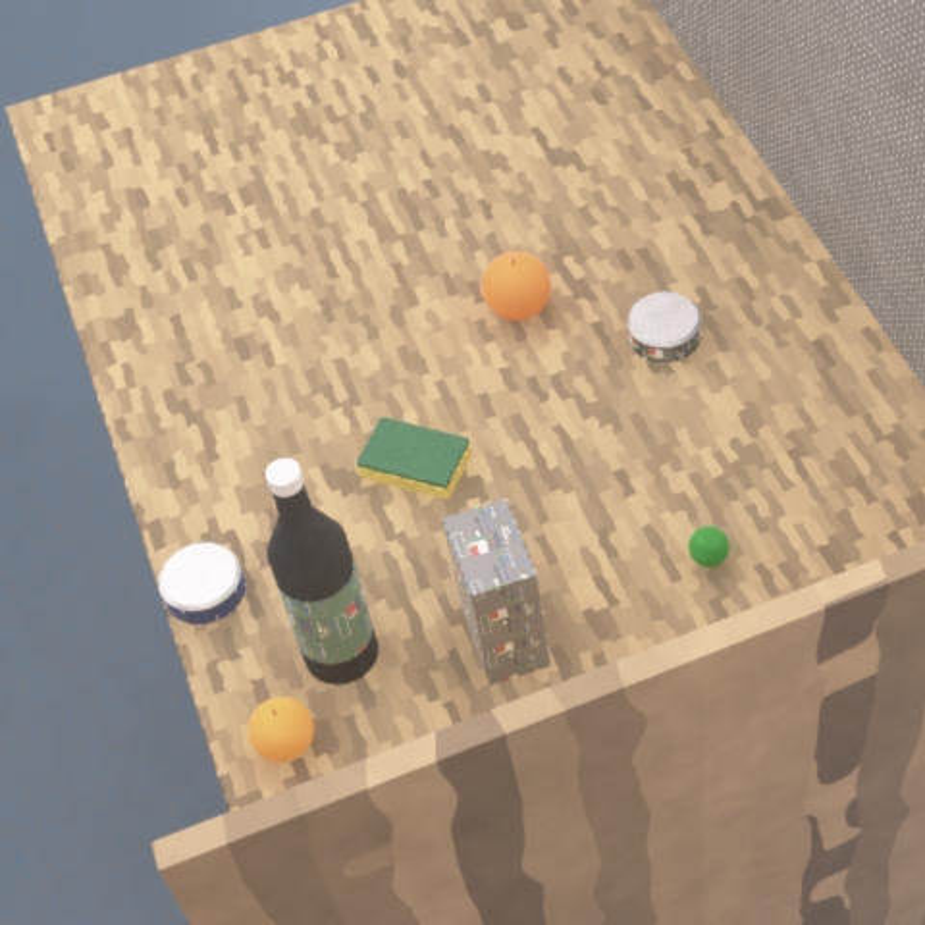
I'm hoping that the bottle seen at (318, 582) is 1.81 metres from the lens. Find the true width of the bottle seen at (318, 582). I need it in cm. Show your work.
Depth ≈ 166.7 cm
Edges: (276, 583), (351, 558)
Apparent size = sqrt((351 - 276)^2 + (583 - 558)^2) = 79 px
Focal length ≈ 1790 px
Physical size = depth * apparent size / focal length = 166.7 * 79 / 1790 = 7.4 cm
